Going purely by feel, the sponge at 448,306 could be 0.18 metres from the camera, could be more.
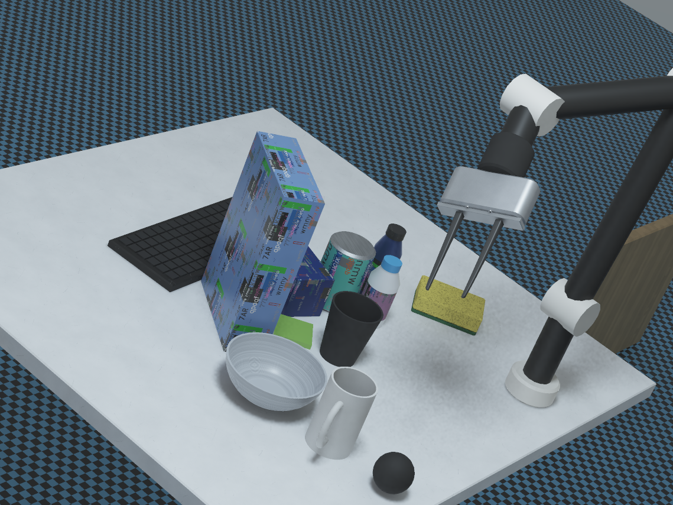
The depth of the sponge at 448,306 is 2.91 metres.
